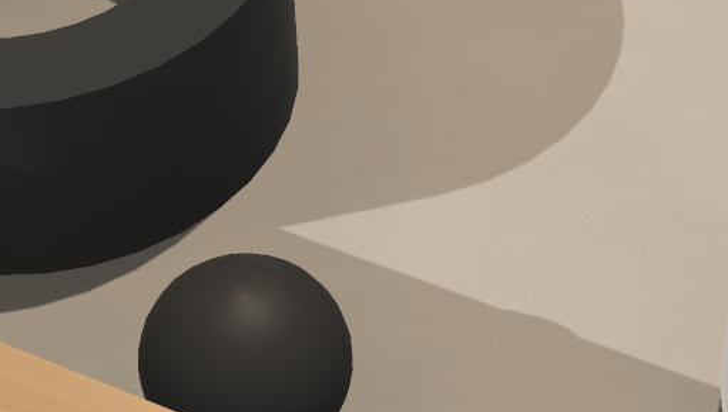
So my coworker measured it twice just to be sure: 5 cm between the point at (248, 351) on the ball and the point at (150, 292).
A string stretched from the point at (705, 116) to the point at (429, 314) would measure 7 cm.
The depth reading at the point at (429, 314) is 32 cm.
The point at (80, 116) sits 31 cm from the camera.
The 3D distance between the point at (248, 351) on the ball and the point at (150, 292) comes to 5 cm.
